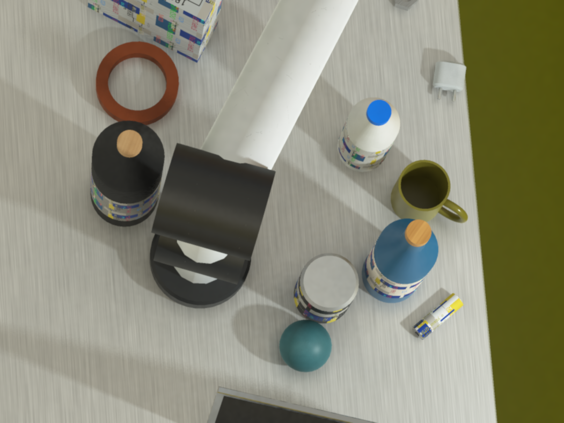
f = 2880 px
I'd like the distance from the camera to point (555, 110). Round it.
approx. 4.8 m
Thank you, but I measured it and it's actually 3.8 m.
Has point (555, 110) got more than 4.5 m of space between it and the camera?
no
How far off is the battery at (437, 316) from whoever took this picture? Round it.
approx. 3 m
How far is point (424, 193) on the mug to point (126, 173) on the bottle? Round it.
approx. 0.4 m
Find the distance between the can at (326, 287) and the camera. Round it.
approx. 2.9 m
